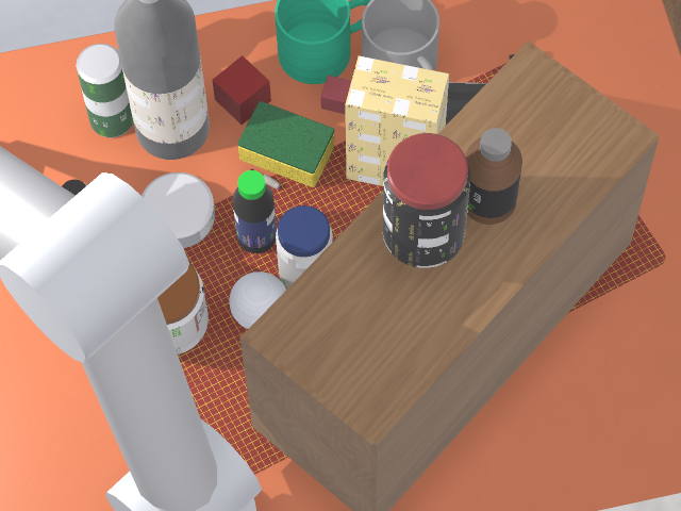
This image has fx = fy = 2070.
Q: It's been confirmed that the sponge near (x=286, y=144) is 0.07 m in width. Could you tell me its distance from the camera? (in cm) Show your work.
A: Physical span ≈ 7.0 cm (your figure)
Endpoints: (275, 173), (297, 115)
Span in pixels = √((297 − 275)² + (173 − 115)²) = 62 px
Depth = focal length × physical span / span in pixels = 2070 × 7.0 / 62 = 233.7 cm
